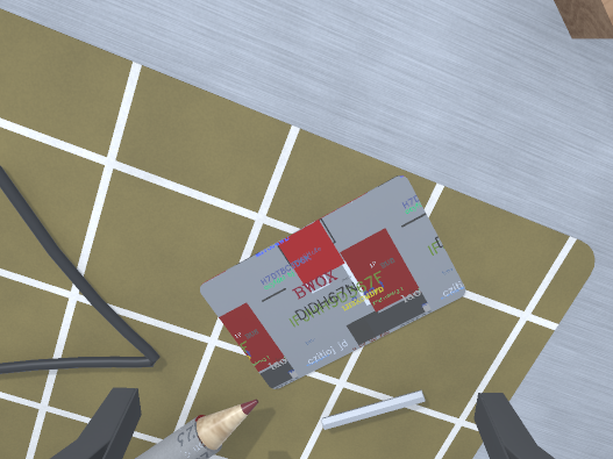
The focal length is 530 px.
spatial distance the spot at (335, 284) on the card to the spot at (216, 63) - 8.7 cm
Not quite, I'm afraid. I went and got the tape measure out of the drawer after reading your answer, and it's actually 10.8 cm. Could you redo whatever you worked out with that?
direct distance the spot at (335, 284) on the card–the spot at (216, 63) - 10.8 cm
